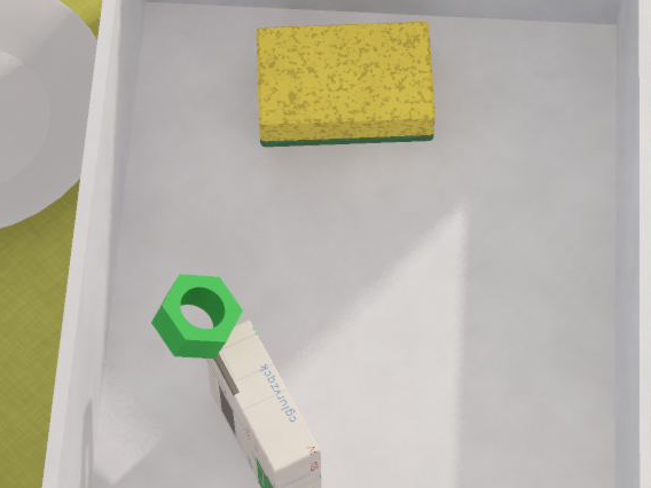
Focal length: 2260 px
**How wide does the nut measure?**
0.038 m

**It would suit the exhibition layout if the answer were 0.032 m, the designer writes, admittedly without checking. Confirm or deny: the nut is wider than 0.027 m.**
Yes

